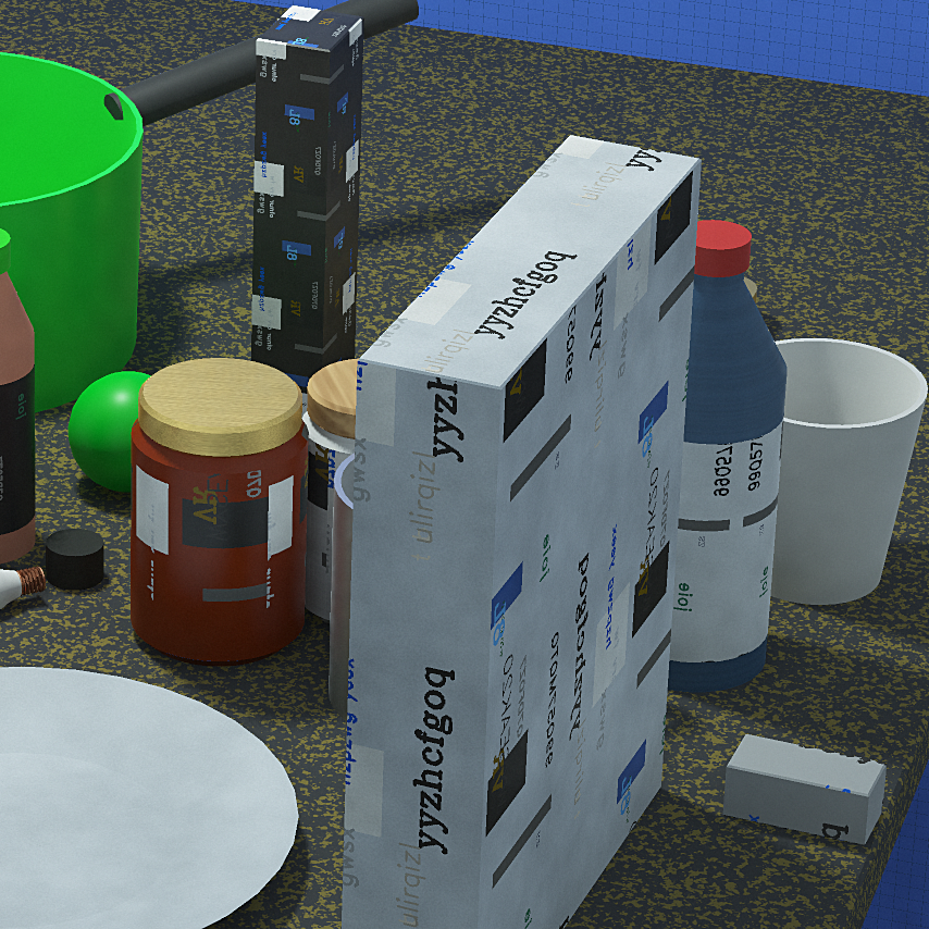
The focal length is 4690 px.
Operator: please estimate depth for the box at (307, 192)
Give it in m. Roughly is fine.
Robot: 2.2 meters
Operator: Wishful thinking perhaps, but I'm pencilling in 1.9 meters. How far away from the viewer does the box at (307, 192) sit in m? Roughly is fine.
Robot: 2.2 meters
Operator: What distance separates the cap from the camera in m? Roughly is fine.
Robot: 2.1 meters
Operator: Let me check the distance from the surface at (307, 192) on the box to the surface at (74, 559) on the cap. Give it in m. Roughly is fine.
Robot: 0.2 meters
